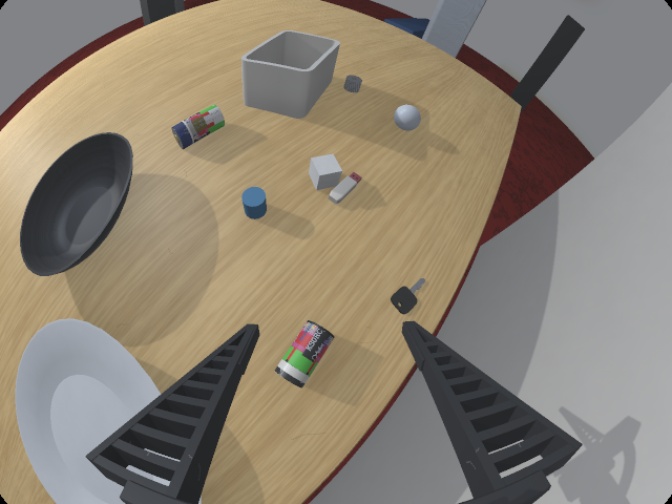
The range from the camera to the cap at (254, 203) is 22.6 centimeters.
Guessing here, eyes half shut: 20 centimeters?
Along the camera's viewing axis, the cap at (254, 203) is 22.6 centimeters out.
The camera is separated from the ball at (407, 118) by 31.6 centimeters.
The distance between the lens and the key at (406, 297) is 24.1 centimeters.
